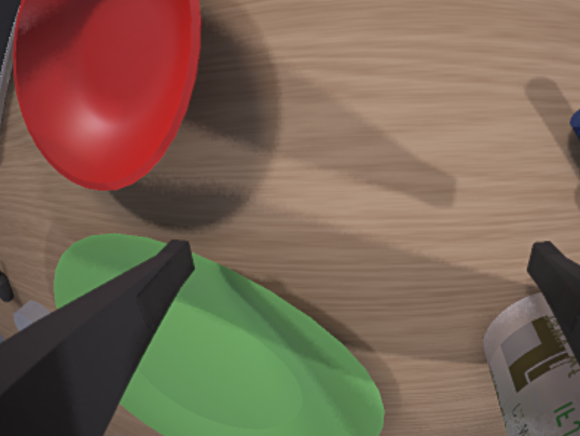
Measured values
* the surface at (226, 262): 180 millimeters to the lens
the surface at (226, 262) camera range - 180 millimeters
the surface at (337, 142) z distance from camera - 137 millimeters
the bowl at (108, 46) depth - 140 millimeters
